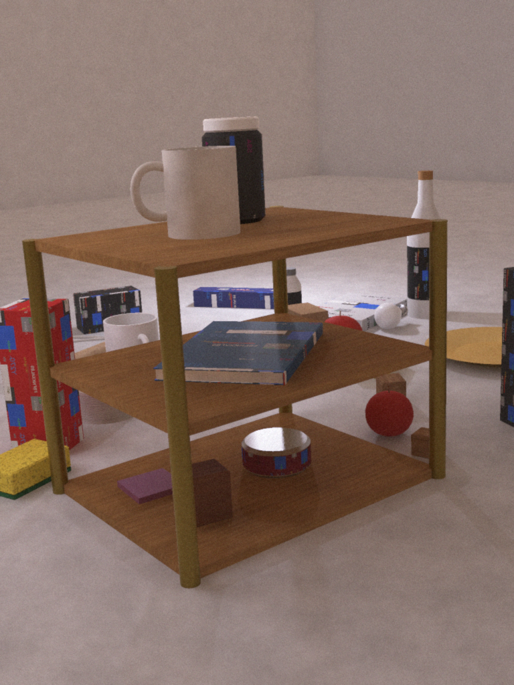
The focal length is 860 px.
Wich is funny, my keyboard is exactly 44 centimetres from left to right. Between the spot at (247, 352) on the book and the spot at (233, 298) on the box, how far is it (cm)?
About 101.3 centimetres apart.

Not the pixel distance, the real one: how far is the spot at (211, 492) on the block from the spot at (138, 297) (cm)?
That's roughly 98.4 centimetres.

